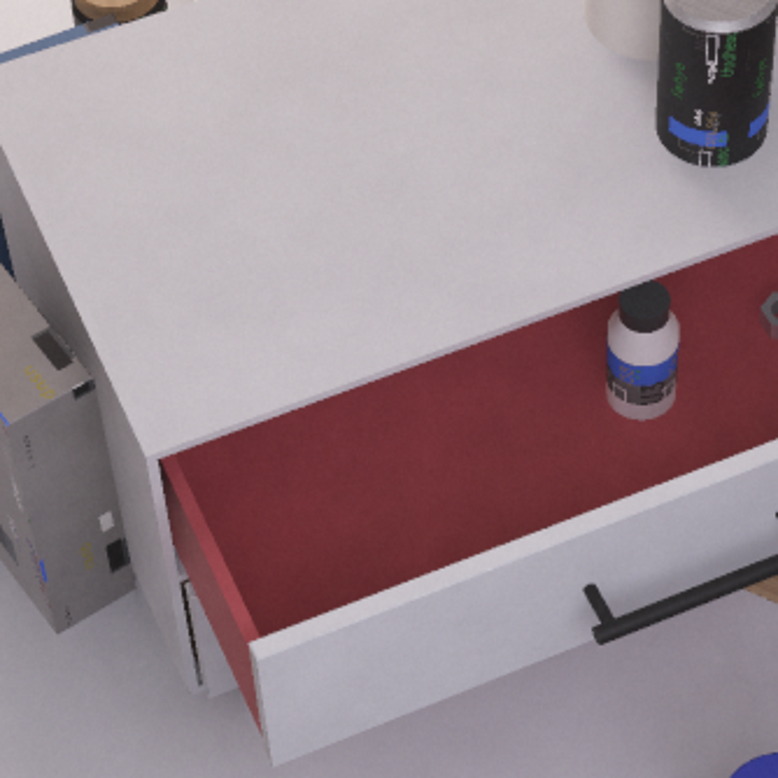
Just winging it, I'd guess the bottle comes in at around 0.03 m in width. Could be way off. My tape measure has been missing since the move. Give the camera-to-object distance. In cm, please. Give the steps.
True size ≈ 3.9 cm
Edges: (609, 347), (676, 351)
Size in pixels = √((676 − 609)² + (351 − 347)²) = 67 px
Focal length ≈ 2930 px
Depth = focal length × true size ÷ size in pixels = 2930 × 3.9 ÷ 67 = 170.6 cm
